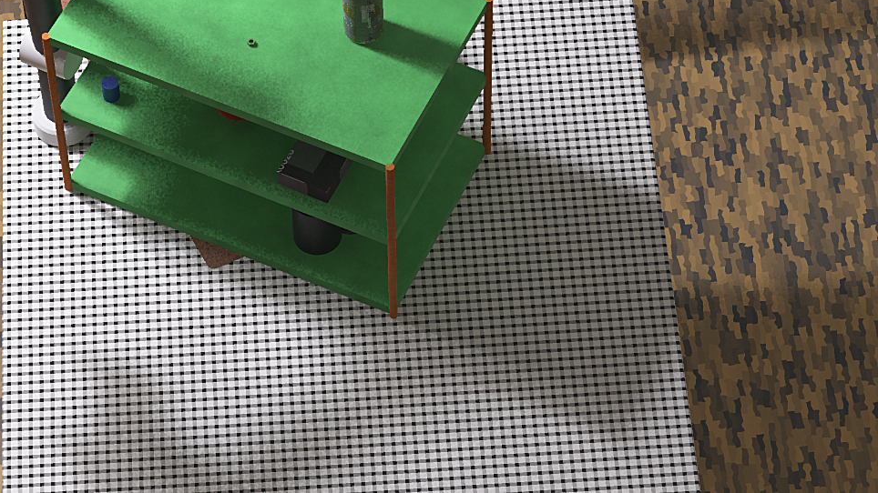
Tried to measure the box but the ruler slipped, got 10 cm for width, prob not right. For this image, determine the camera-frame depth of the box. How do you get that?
Real span ≈ 8.0 cm
Edge pixels: (285, 160), (339, 181)
Span in the image = √((339 - 285)² + (181 - 160)²) = 58 px
Focal length ≈ 3500 px
Depth = focal length · real span / span in the image = 3500 · 8.0 / 58 = 482.8 cm
